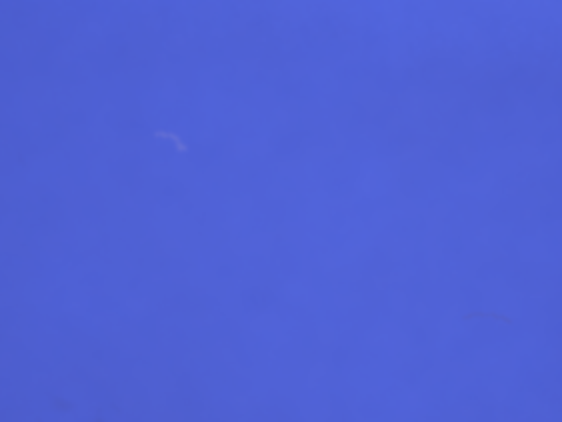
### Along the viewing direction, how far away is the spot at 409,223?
135 mm

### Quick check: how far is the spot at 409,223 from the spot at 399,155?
13 mm

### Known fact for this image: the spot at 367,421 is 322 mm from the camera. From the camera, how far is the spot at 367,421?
322 mm

